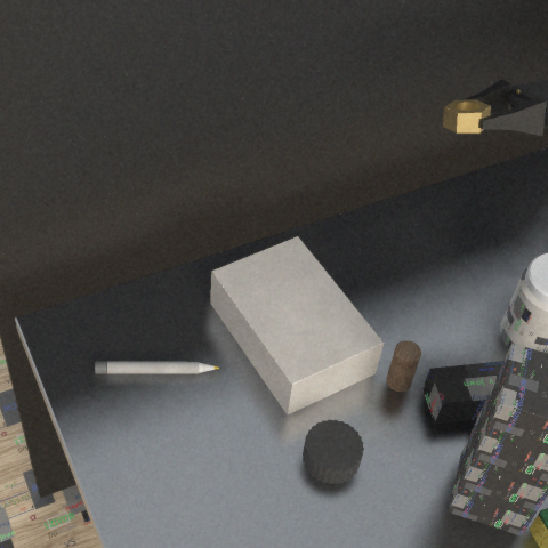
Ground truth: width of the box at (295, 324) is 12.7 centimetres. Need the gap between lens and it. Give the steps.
Real size = 12.7 cm (as stated)
Endpoints: (247, 354), (341, 289)
Size in pixels = √((341 - 247)² + (354 - 289)²) = 114 px
Focal length ≈ 950 px
Depth = focal length · real size / size in pixels = 950 · 12.7 / 114 = 105.8 cm
